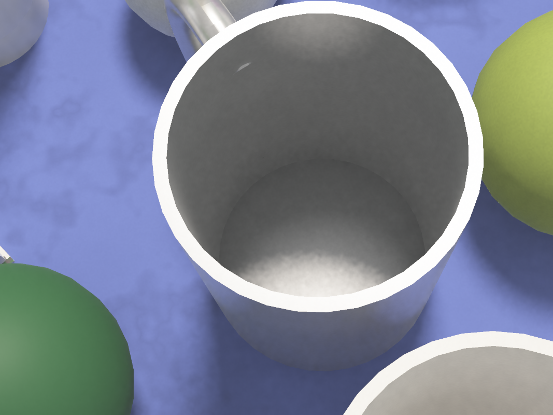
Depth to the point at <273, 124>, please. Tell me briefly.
Roughly 254 mm.
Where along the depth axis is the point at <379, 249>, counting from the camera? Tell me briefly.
About 279 mm.
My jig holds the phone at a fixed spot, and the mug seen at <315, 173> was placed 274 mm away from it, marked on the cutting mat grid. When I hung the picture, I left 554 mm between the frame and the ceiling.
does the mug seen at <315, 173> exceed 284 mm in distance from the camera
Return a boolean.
False
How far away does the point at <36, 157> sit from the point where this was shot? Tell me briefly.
That's 285 mm.
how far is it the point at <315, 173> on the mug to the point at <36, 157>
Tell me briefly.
87 mm
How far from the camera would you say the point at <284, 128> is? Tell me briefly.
248 mm.
